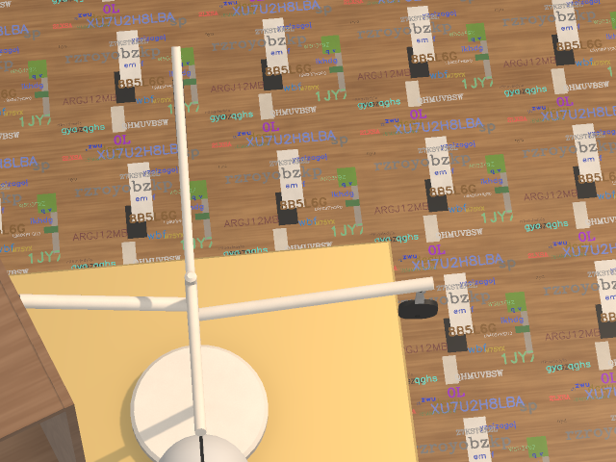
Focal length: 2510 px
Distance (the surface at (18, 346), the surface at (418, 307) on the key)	0.38 m
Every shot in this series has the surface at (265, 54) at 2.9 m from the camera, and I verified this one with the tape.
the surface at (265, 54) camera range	2.9 m
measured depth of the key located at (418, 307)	1.7 m
